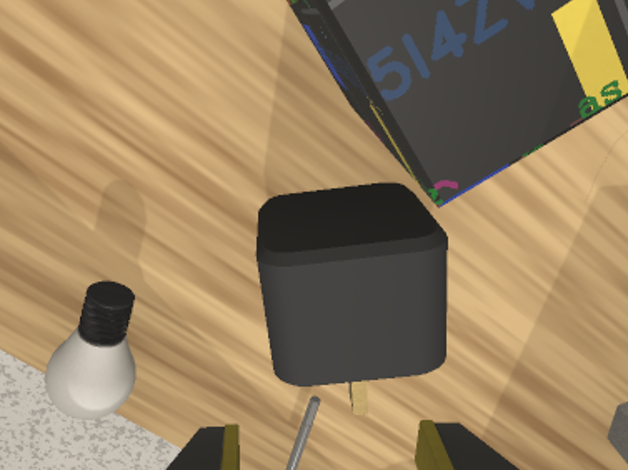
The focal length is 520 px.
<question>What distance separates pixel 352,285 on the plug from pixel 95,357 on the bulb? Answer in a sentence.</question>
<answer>From pixel 352,285 on the plug to pixel 95,357 on the bulb it is 79 mm.</answer>
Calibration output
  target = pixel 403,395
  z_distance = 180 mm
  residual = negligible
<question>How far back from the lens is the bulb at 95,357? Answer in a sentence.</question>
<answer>The scene depth at the bulb at 95,357 is 140 mm.</answer>
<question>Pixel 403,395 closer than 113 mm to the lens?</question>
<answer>No</answer>
